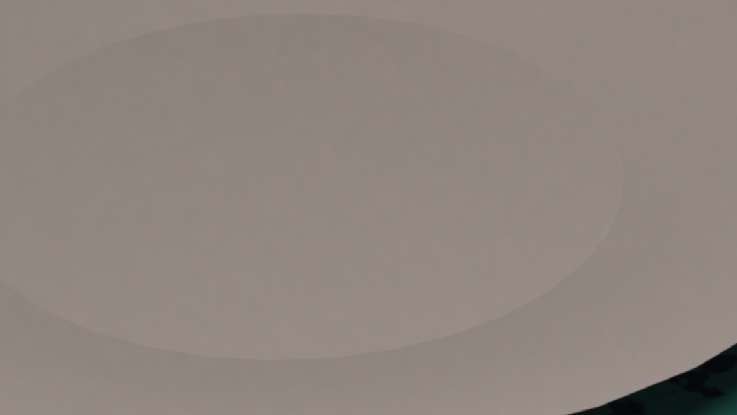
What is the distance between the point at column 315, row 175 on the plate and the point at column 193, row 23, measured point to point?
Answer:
7 centimeters
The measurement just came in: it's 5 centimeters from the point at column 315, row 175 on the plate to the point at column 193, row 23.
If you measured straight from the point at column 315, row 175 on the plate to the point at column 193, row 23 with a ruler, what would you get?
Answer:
5 centimeters
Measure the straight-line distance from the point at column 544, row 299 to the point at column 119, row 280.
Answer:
6 centimeters
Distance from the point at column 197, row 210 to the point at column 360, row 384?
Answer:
5 centimeters
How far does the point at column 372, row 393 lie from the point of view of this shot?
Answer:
34 centimeters
